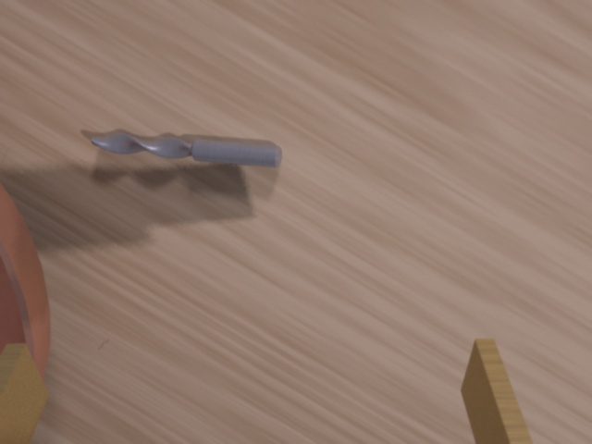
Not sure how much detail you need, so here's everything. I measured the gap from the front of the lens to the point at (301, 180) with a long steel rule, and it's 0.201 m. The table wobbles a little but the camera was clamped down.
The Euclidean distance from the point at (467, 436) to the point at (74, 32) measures 0.213 m.
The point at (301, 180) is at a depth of 0.201 m.
